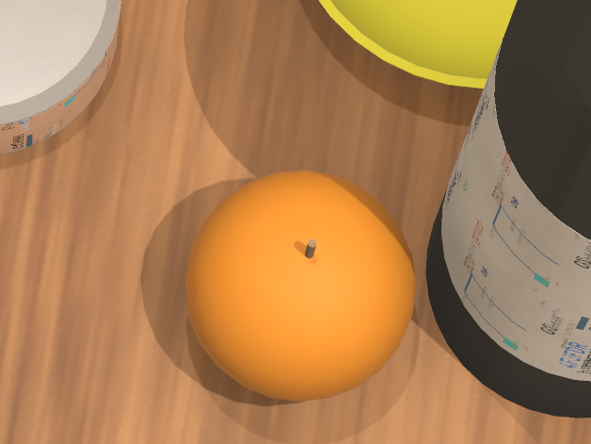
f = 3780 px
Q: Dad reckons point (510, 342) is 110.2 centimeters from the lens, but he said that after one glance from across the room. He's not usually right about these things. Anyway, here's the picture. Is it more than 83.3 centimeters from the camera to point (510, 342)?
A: Yes
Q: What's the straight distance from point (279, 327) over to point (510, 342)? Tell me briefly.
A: The direct distance between point (279, 327) and point (510, 342) works out to 6.6 centimeters.
